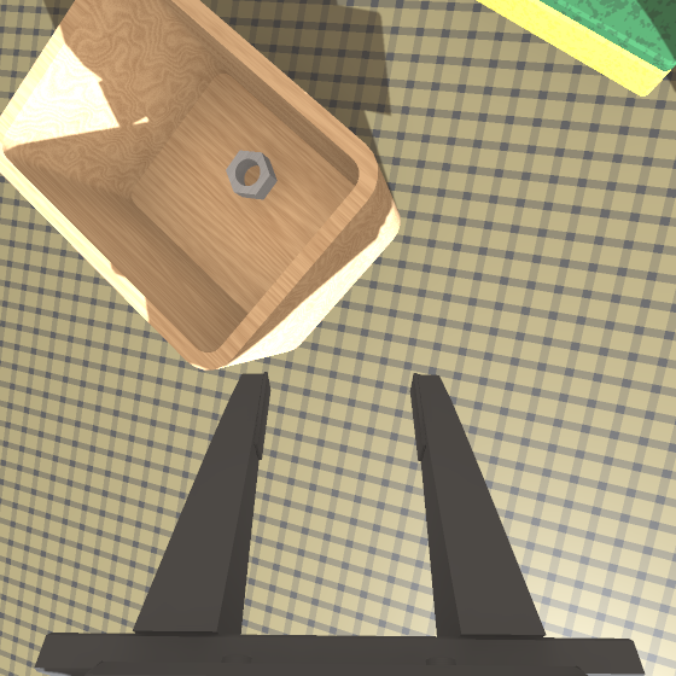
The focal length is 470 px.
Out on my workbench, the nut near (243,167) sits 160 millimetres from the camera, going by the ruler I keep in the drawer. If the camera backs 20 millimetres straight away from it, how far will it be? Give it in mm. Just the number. 180
